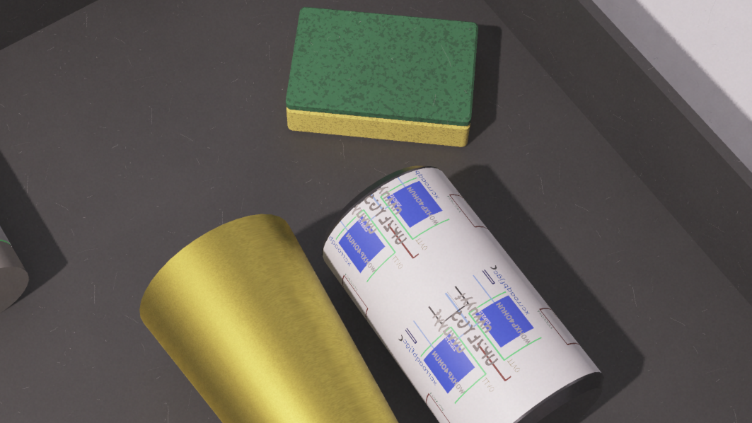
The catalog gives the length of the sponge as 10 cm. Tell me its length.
10 cm
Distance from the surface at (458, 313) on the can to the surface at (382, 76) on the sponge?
16.4 cm
